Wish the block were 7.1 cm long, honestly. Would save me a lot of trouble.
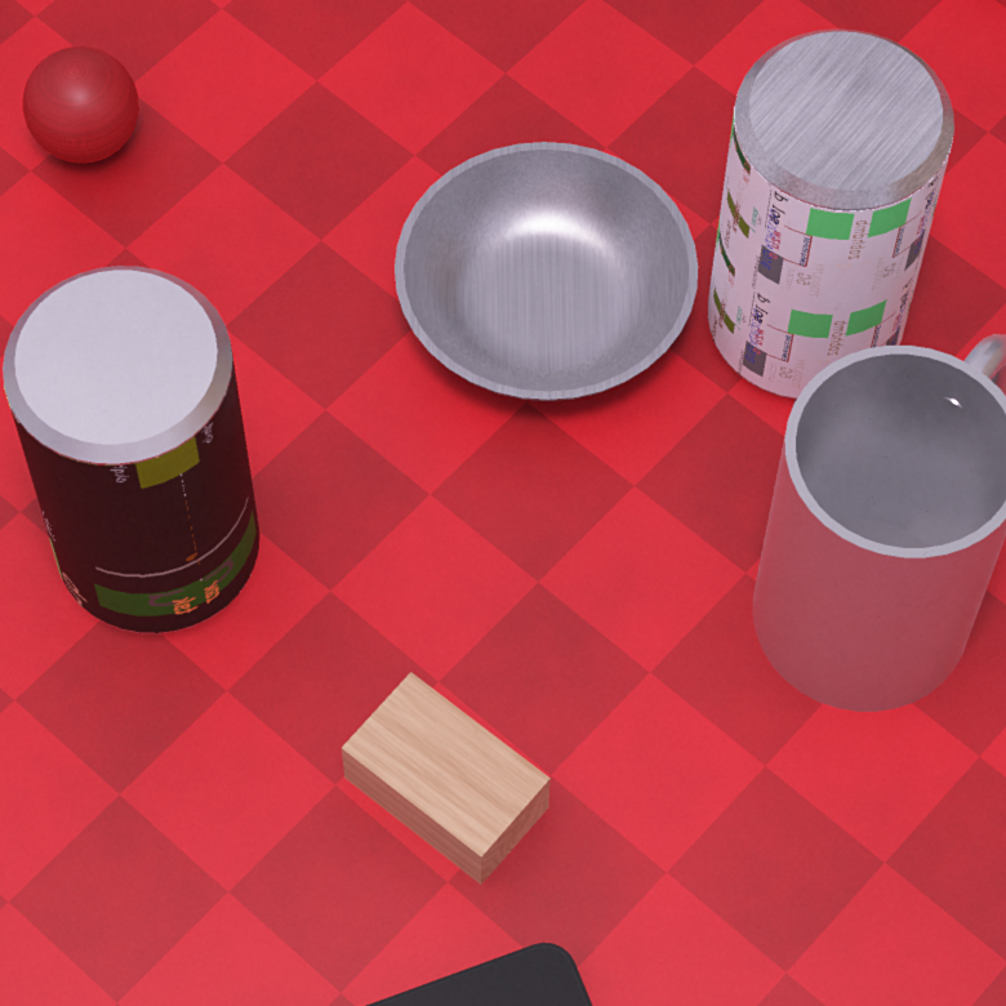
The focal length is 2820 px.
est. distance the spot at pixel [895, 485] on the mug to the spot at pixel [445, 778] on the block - 17.2 cm.
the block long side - 5.8 cm.
